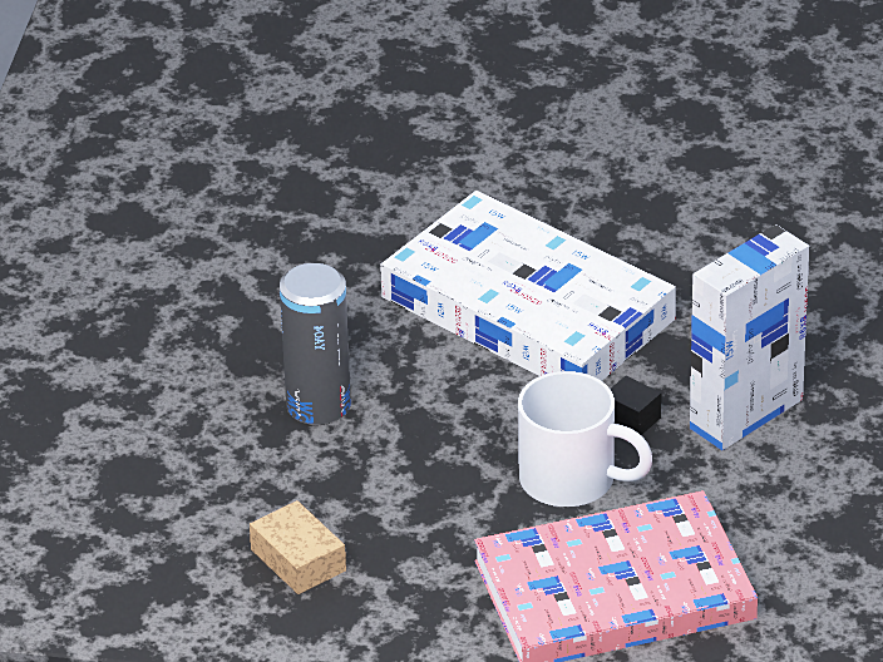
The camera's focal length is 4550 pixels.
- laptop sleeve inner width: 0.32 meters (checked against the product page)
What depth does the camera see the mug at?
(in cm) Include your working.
Physical span ≈ 9.7 cm
Edges: (519, 440), (641, 436)
Span in the image = √((641 - 519)² + (440 - 436)²) = 122 px
Distance from the camera = focal length × physical span / span in the image = 4550 × 9.7 / 122 = 361.8 cm
